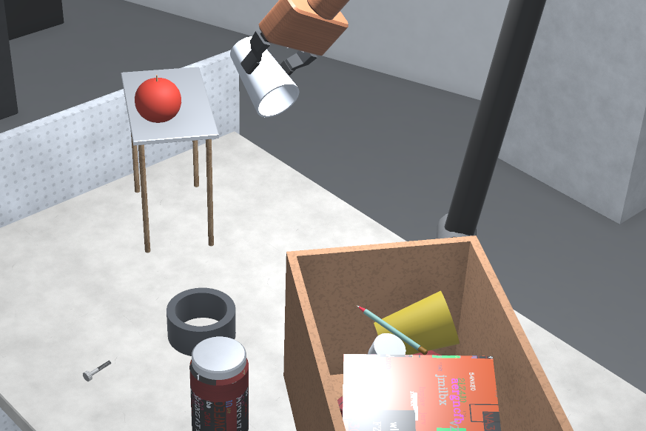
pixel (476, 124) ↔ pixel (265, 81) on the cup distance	0.3 m
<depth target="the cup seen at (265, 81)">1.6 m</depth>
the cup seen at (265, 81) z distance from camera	1.6 m
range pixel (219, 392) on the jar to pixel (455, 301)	0.4 m
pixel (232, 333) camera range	1.7 m
